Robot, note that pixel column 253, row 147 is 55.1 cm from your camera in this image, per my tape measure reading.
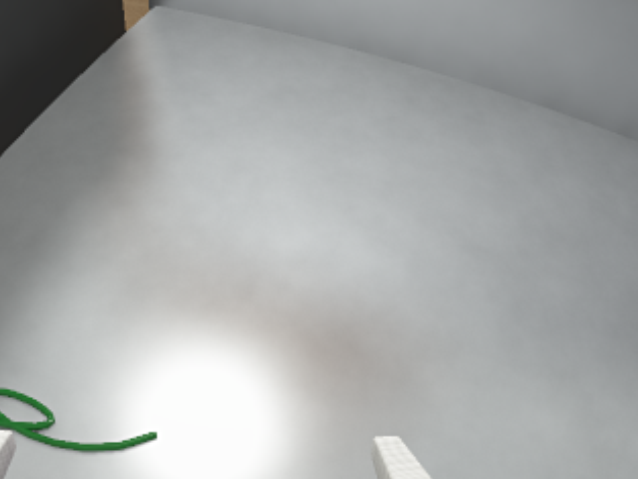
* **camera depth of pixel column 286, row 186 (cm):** 52.3
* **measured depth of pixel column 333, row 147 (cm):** 56.7
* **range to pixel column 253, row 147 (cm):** 55.1
